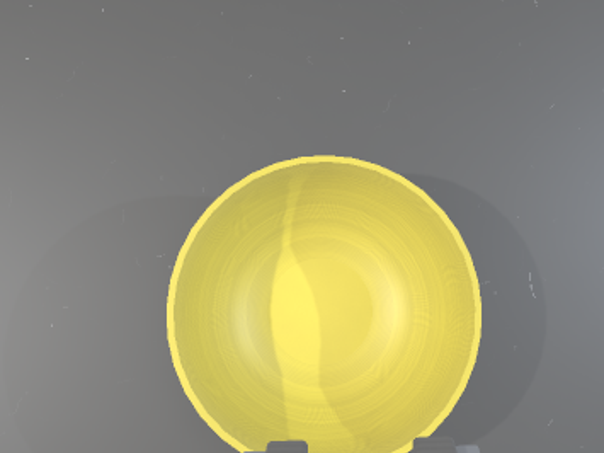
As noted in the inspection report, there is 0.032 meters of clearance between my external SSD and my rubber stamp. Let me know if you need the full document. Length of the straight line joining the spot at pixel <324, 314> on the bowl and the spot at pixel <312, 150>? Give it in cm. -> My estimate is 9 centimeters.
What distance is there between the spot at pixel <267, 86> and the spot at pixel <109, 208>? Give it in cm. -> They're about 10.9 centimeters apart.
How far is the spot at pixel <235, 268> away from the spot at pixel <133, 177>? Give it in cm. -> Approximately 7.7 centimeters.
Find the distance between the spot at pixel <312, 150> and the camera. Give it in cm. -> Maybe 34.2 centimeters.
